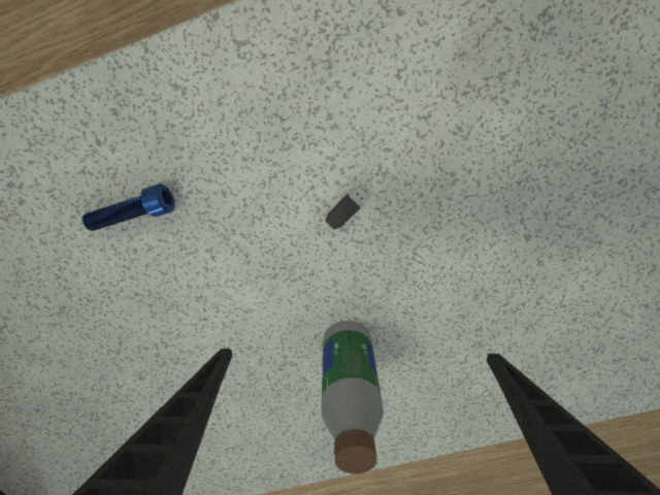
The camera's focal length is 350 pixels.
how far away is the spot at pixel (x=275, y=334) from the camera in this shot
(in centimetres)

35.8cm

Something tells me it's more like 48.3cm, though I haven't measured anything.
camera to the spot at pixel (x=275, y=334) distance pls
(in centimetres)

35.8cm

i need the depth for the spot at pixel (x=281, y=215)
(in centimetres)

30.4cm

